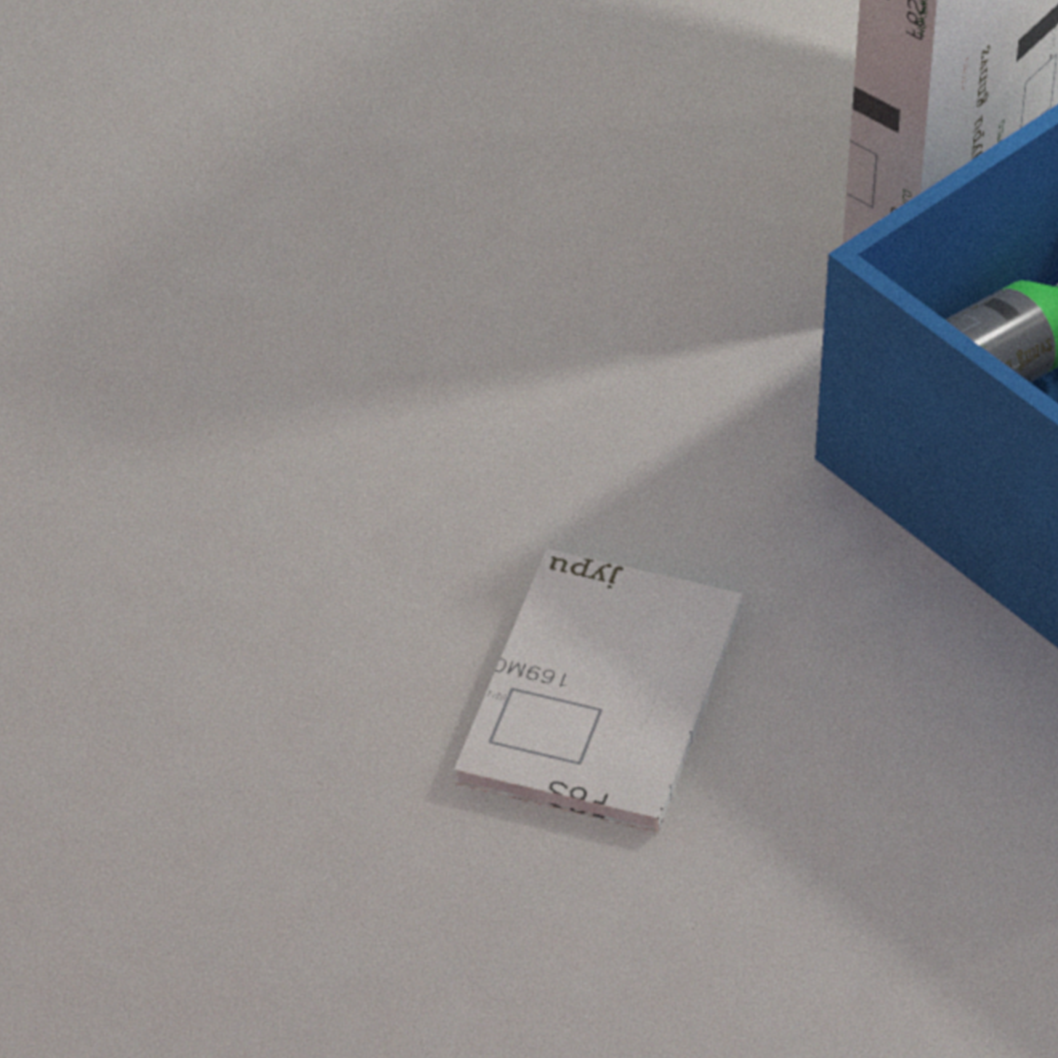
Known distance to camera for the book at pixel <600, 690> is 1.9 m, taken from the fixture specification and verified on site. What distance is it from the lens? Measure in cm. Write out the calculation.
Depth = 190.0 cm (your figure)
Answer: 190.0 cm
